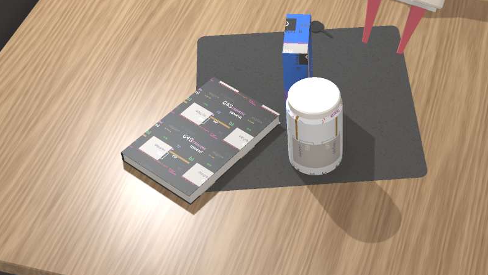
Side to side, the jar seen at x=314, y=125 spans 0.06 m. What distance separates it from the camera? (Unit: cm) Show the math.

Actual size = 6.0 cm (your figure)
Opposite edges: (287, 126), (342, 126)
Size in the image = 342 − 287 = 55 px
Focal length ≈ 940 px
Distance from the camera = focal length × actual size / size in the image = 940 × 6.0 / 55 = 102.5 cm
